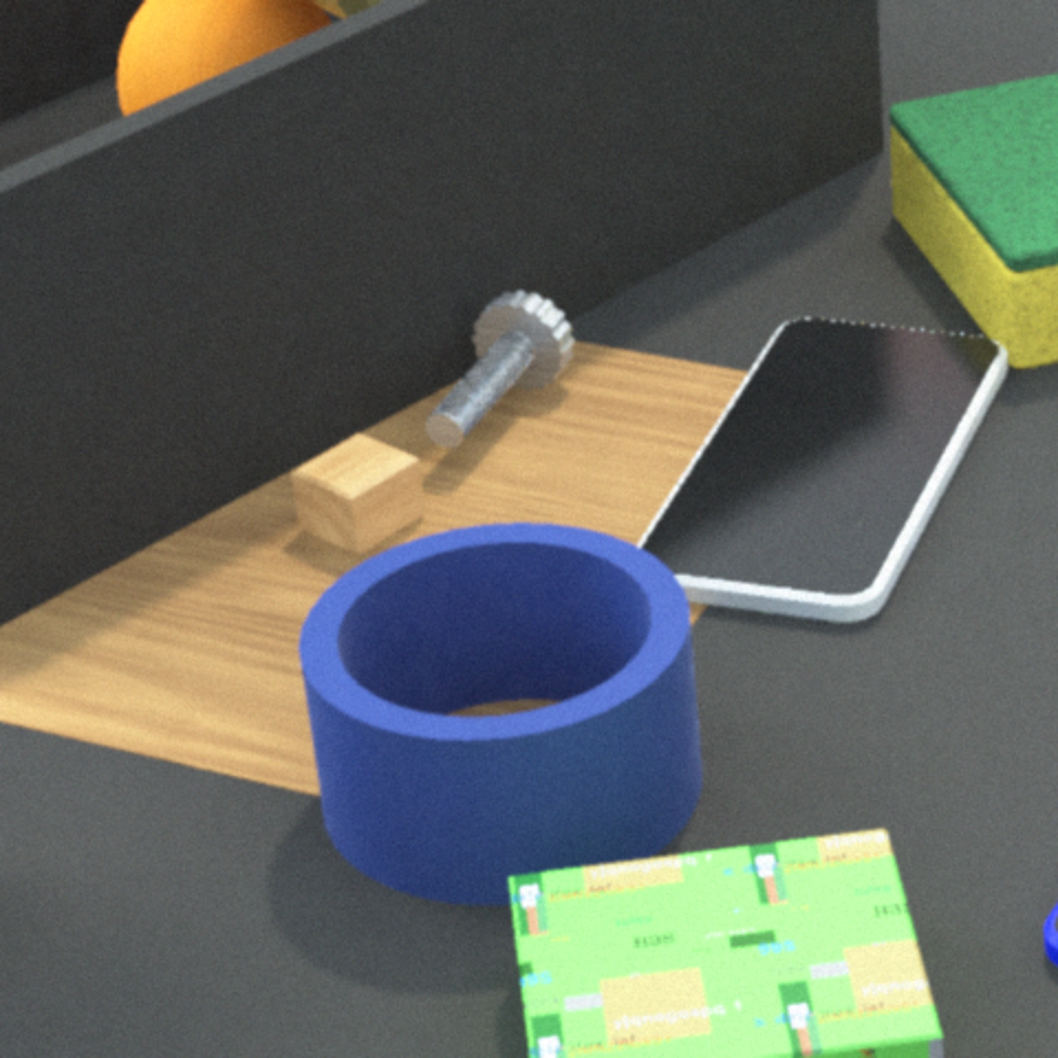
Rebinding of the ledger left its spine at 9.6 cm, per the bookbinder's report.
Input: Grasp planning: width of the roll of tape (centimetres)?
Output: 9.1
